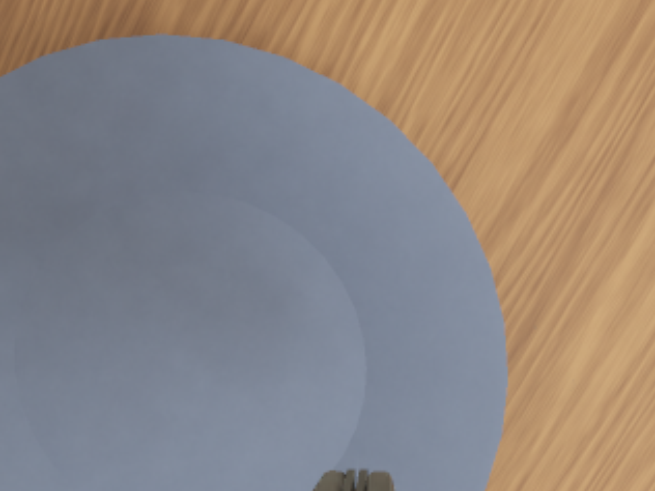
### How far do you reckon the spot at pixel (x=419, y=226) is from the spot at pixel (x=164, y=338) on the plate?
approx. 7 cm

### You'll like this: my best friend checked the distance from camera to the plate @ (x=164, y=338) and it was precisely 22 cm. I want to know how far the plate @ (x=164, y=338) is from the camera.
22 cm

